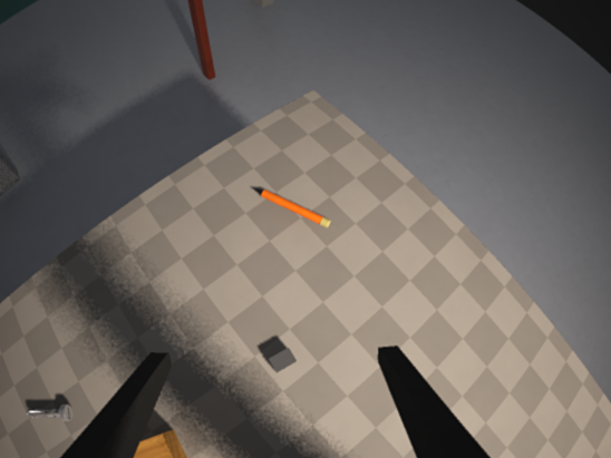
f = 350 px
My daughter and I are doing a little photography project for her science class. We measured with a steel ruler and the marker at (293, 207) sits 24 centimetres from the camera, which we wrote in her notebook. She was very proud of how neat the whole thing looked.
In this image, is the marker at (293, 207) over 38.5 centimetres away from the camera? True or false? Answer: False.
